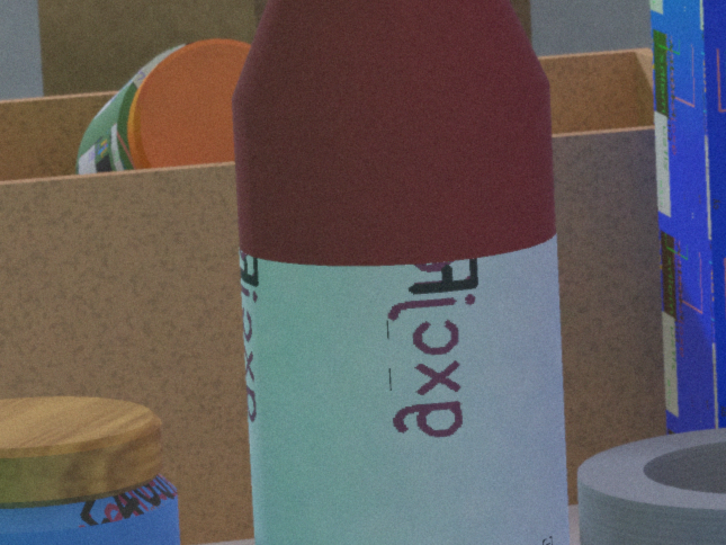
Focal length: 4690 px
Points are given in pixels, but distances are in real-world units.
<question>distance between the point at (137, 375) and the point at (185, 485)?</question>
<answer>About 39 millimeters, straight-line.</answer>
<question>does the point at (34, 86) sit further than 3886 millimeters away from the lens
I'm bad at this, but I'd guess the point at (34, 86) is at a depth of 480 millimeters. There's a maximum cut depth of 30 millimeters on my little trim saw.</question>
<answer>yes</answer>
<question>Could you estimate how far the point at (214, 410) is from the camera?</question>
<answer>Approximately 1477 millimeters.</answer>
